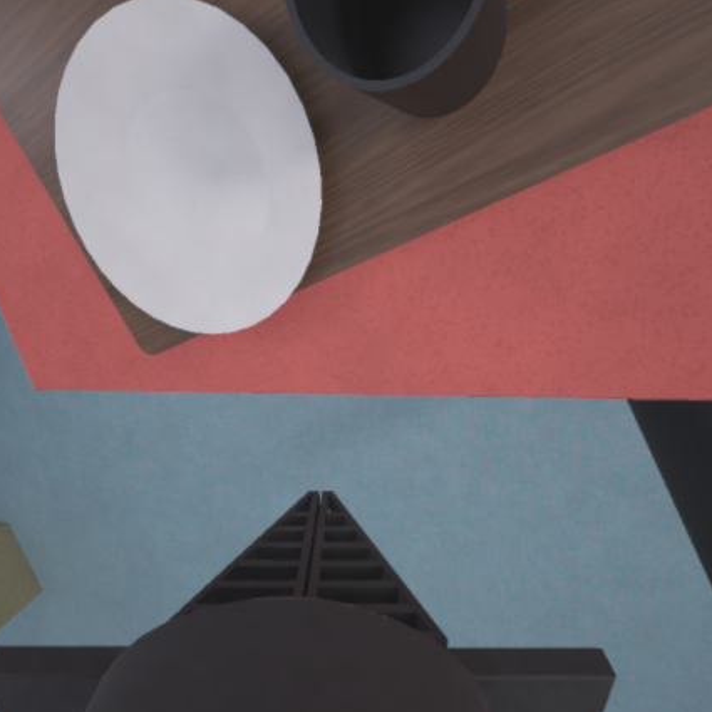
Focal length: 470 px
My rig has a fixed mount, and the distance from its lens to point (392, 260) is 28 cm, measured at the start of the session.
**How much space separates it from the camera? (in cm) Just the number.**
28

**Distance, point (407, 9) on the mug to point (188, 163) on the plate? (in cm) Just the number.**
14

